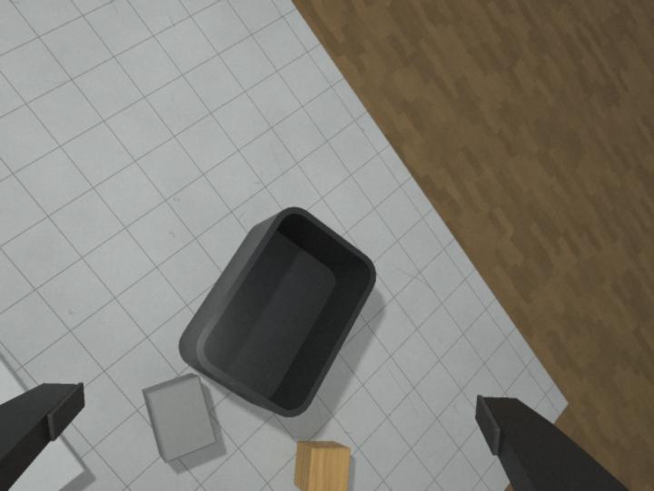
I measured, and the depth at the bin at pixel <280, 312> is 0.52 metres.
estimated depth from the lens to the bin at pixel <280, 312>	0.52 metres
